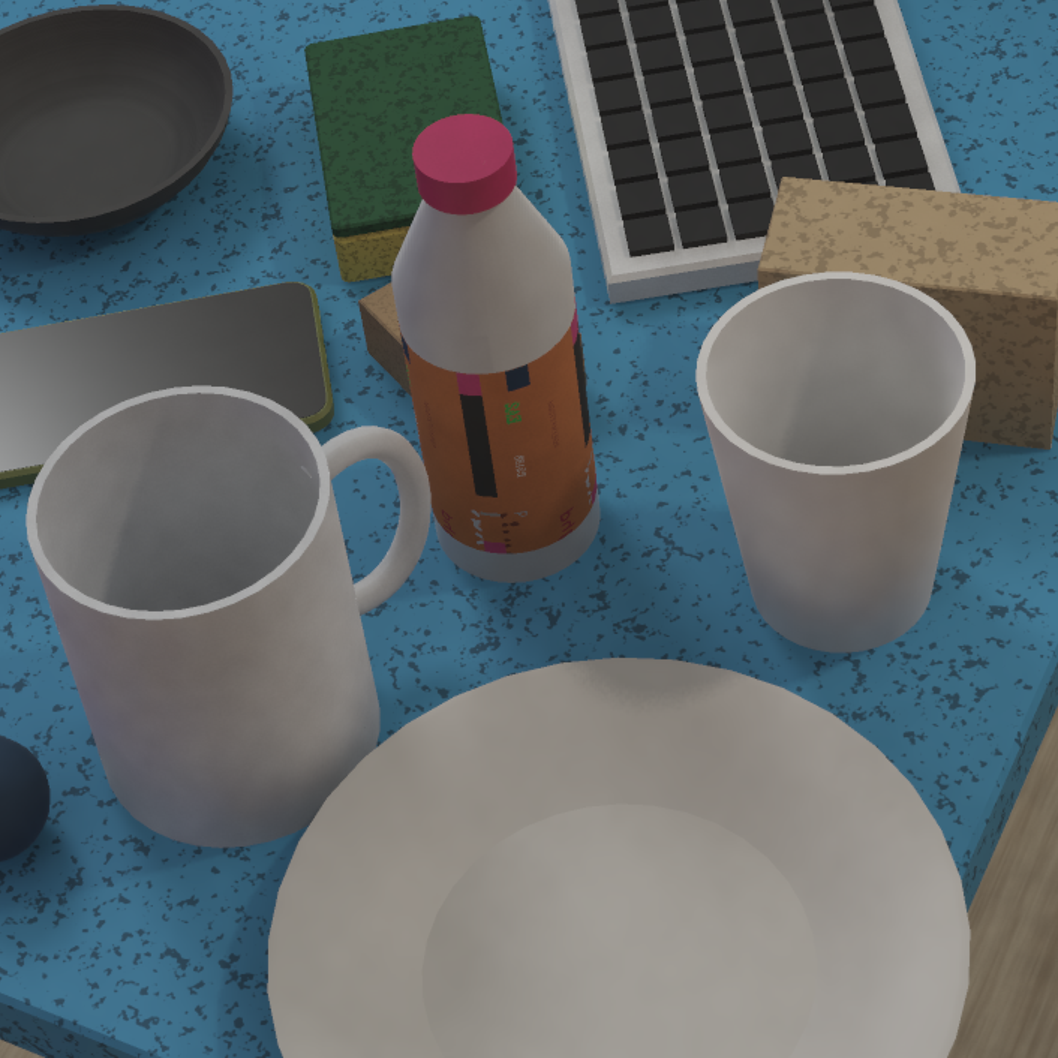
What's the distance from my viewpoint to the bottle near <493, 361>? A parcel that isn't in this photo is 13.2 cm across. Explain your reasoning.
True size ≈ 5.4 cm
Endpoints: (405, 358), (579, 337)
Apparent size = √((579 - 405)² + (358 - 337)²) = 175 px
Focal length ≈ 3030 px
Distance from the camera = focal length × true size / apparent size = 3030 × 5.4 / 175 = 93.5 cm
